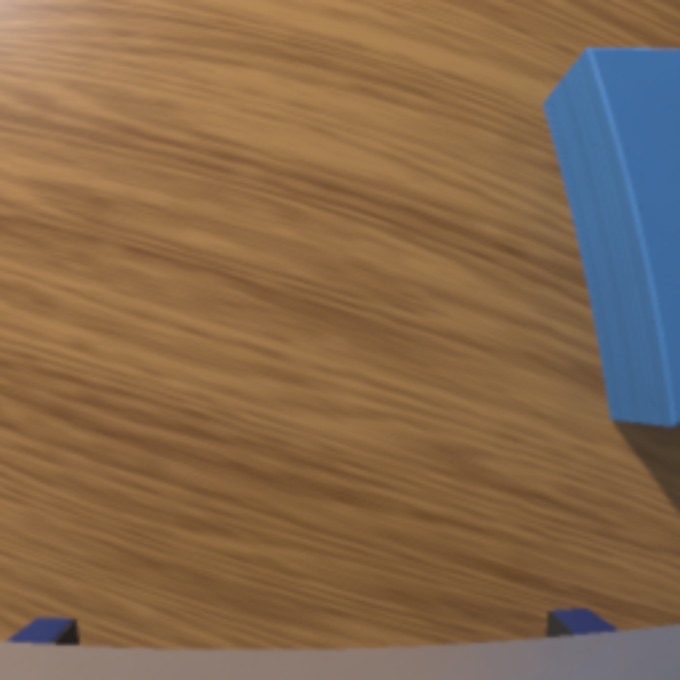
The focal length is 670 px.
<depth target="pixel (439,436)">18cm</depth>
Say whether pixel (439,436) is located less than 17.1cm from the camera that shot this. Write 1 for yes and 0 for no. 0
